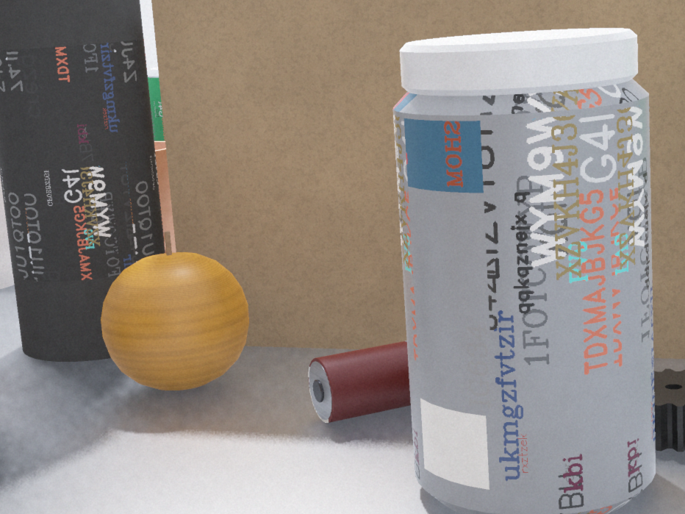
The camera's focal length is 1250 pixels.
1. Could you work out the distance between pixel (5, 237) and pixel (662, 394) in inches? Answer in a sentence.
The 3D distance between pixel (5, 237) and pixel (662, 394) comes to 18.2 in.
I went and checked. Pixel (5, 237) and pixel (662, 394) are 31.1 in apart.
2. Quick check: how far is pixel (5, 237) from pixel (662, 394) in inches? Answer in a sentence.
The direct distance between pixel (5, 237) and pixel (662, 394) works out to 31.1 in.
